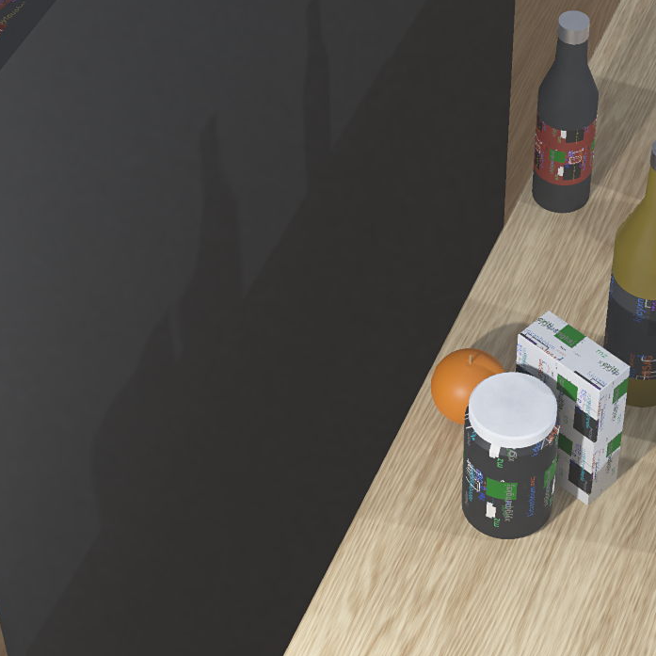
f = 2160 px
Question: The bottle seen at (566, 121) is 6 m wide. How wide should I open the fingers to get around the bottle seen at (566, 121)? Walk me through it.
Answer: 6 m can't be right, so I'll go by the picture.
Distance ≈ 212.8 cm
Endpoints: (538, 109), (597, 113)
Size in the image = √((597 − 538)² + (113 − 109)²) = 59 px
Real size = distance × size in the image ÷ focal length = 212.8 × 59 ÷ 2160 = 5.8 cm
